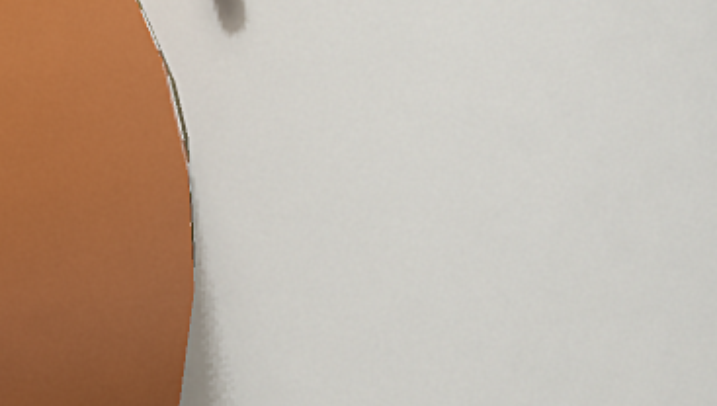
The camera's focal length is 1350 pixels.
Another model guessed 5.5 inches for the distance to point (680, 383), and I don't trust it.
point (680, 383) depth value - 6 inches
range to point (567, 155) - 5.9 inches
